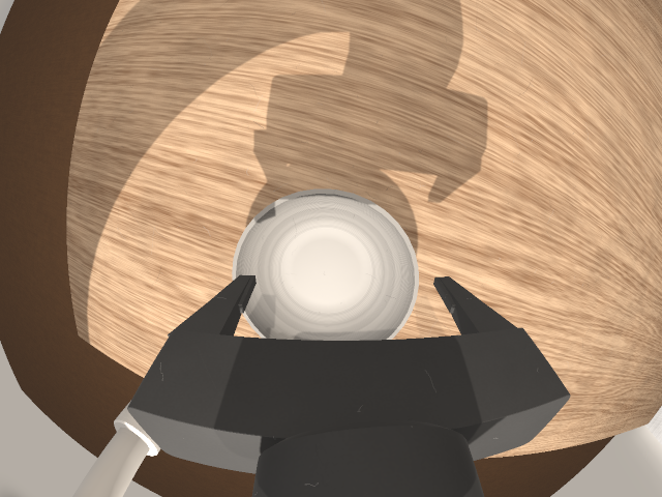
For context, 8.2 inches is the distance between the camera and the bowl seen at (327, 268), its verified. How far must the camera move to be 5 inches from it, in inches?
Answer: 3.2 inches
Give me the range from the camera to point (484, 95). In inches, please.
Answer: 6.7 inches
